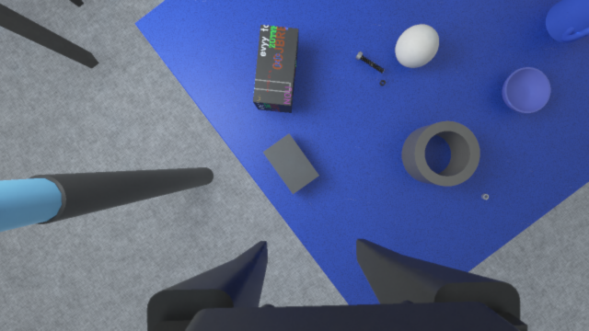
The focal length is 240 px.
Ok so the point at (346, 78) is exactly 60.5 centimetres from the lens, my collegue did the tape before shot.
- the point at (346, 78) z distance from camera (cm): 60.5
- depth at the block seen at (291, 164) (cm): 56.2
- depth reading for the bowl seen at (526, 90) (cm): 59.9
